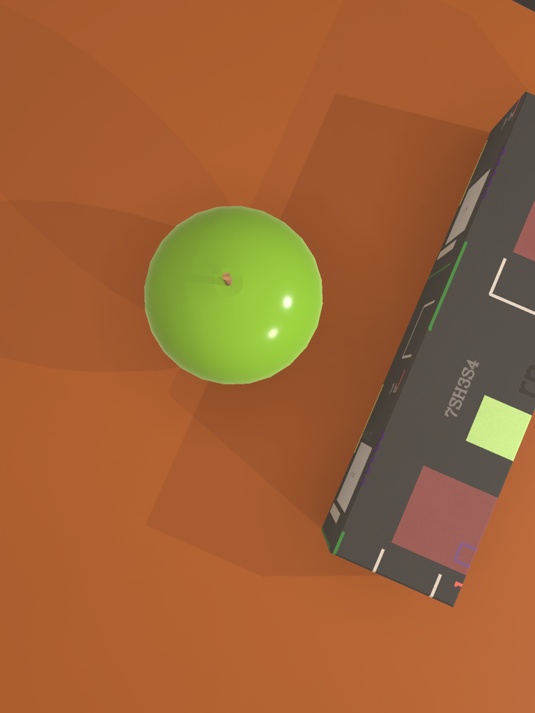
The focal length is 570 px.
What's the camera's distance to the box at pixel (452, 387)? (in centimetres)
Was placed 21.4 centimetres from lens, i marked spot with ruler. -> 21.4 centimetres
